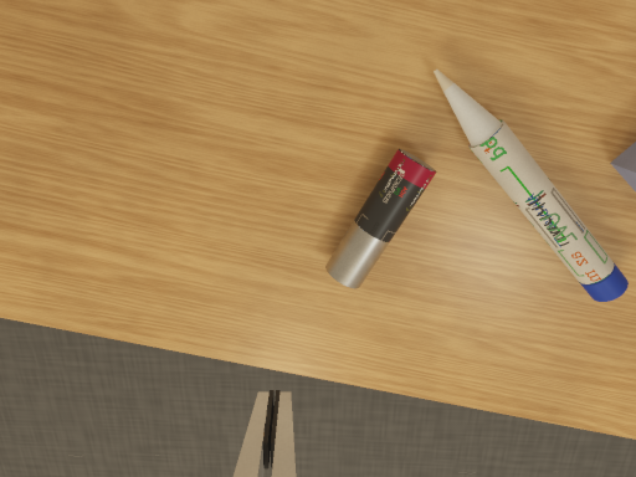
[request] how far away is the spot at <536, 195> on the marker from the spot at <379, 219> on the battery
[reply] Roughly 7.2 cm.
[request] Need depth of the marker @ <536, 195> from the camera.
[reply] Close to 20.8 cm.
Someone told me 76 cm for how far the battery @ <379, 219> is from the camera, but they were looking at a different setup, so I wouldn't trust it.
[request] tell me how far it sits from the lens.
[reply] The battery @ <379, 219> sits about 21.3 cm away.
